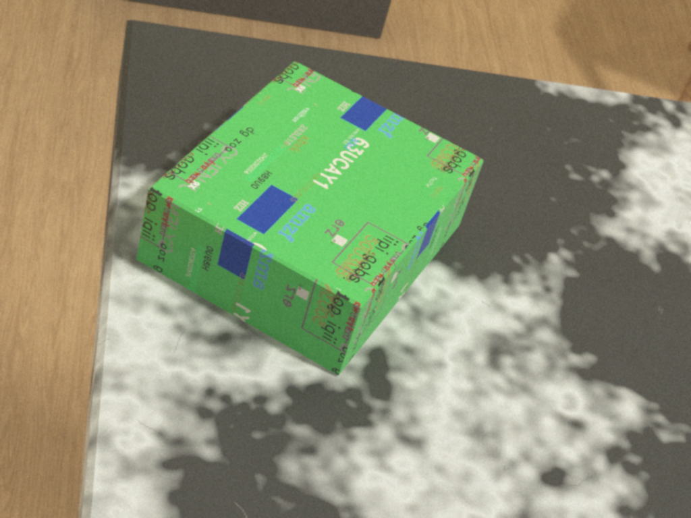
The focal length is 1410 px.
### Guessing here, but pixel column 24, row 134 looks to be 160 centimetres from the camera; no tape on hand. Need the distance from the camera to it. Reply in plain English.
Looks like 182.3 centimetres.

